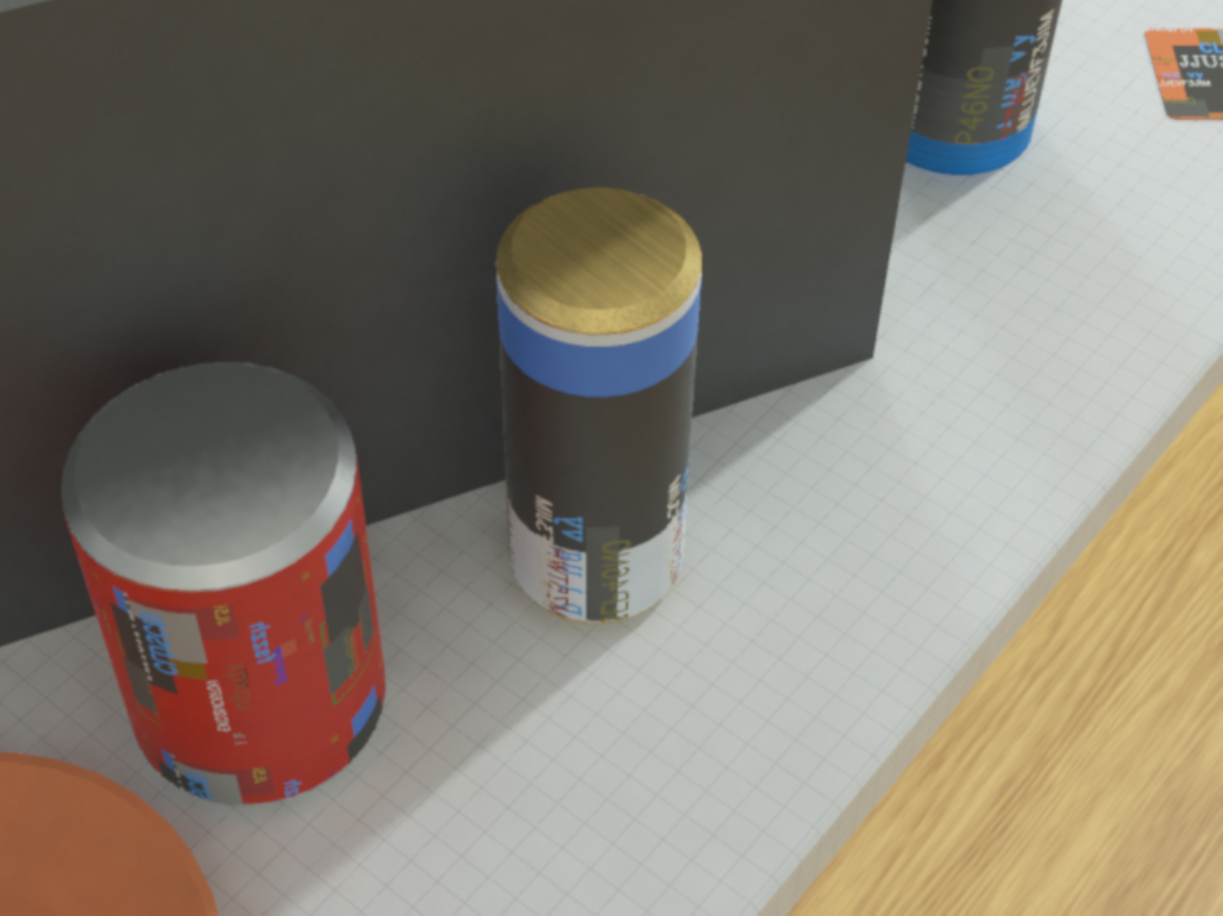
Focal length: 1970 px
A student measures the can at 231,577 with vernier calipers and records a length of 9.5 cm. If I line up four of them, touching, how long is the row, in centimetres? 38 centimetres
